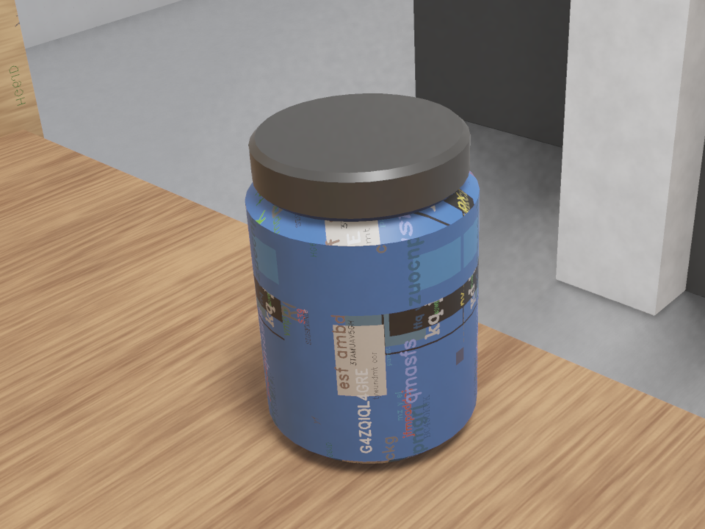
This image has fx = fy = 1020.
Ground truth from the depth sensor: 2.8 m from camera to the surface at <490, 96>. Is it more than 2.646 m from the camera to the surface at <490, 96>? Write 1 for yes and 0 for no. 1
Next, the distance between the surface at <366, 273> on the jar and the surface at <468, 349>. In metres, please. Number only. 0.061
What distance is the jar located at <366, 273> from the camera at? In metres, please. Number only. 0.328
